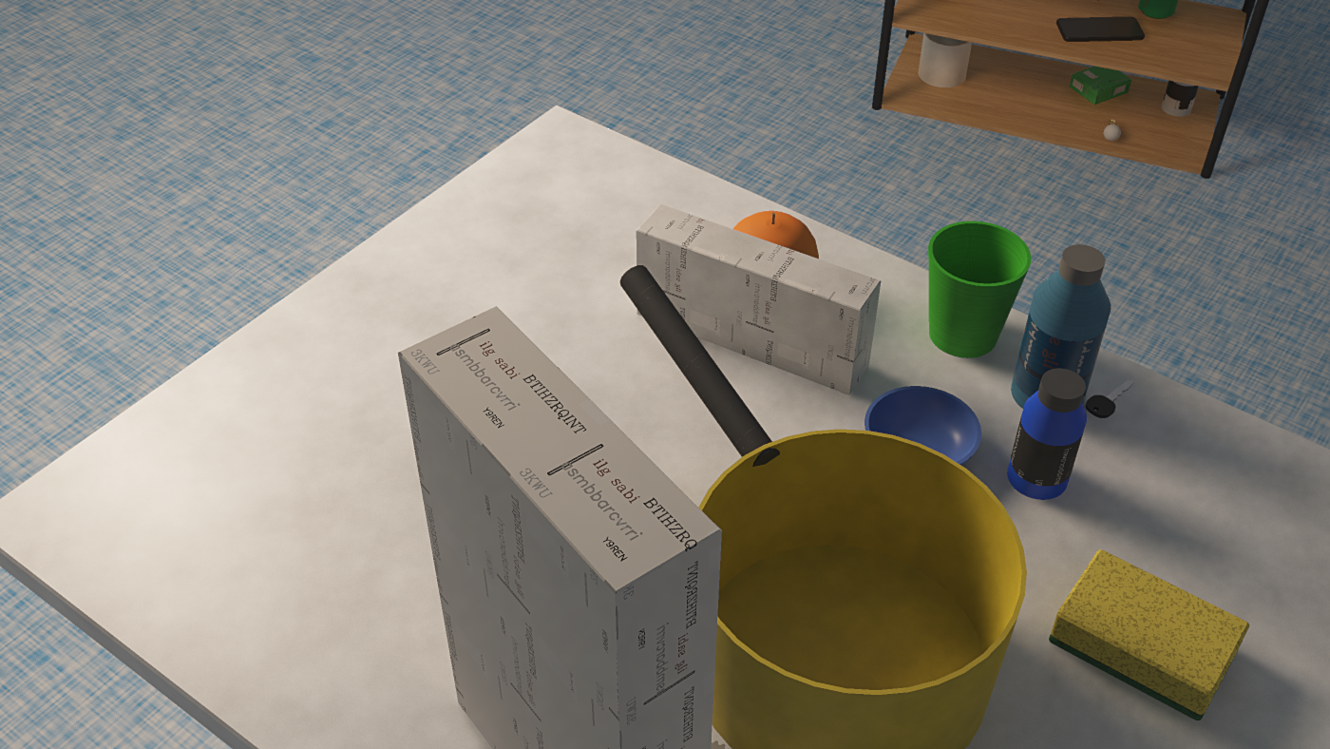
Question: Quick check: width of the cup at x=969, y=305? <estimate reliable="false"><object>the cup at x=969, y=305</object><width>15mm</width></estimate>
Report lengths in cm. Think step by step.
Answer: Distance ≈ 110.2 cm
Opposite edges: (928, 270), (1012, 306)
Size in the image = √((1012 - 928)² + (306 - 270)²) = 91 px
Focal length ≈ 1450 px
Physical size = distance × size in the image / focal length = 110.2 × 91 / 1450 = 6.9 cm
